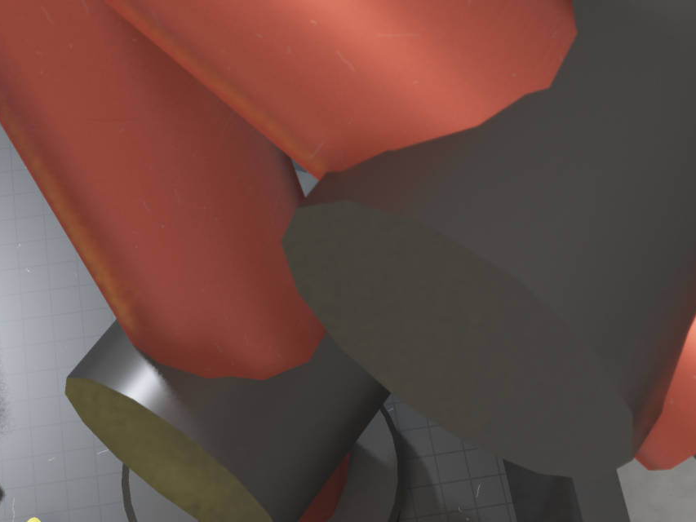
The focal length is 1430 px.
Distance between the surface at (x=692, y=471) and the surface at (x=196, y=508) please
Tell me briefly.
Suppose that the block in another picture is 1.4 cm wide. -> Around 124.7 cm, point to point.
